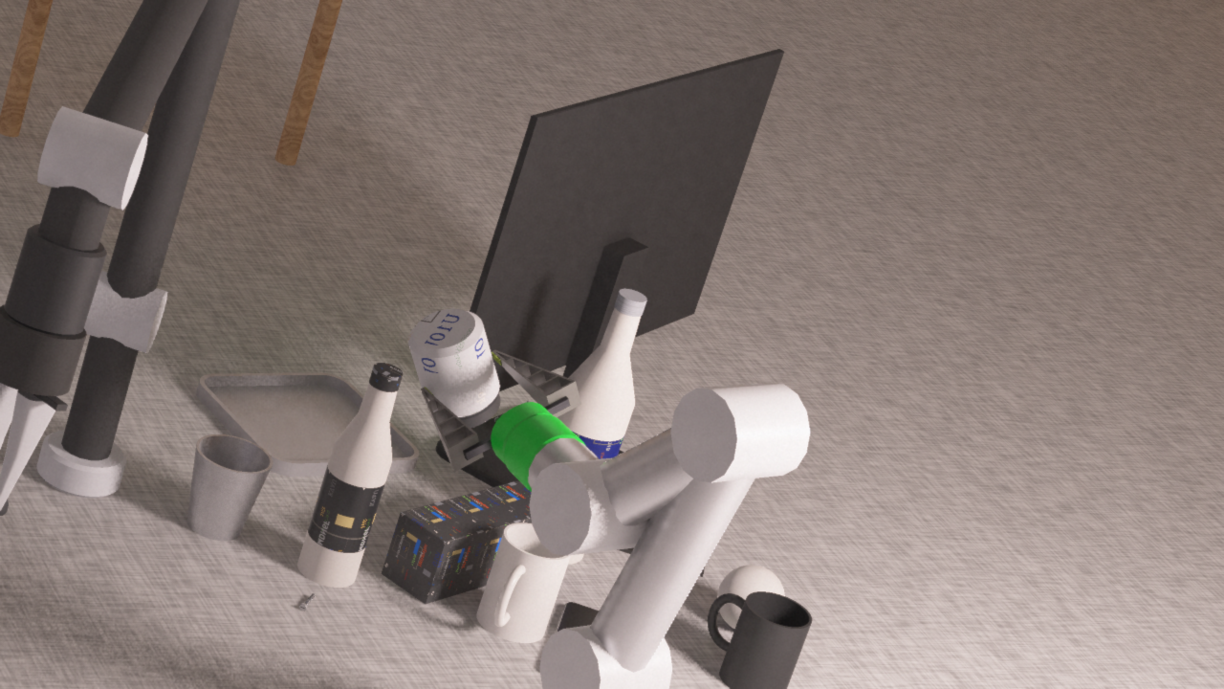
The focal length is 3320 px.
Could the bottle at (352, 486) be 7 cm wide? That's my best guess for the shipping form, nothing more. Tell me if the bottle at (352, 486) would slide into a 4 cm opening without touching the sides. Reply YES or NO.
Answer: NO.
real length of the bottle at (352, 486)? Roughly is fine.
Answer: I'd put the bottle at (352, 486) at 24 cm.
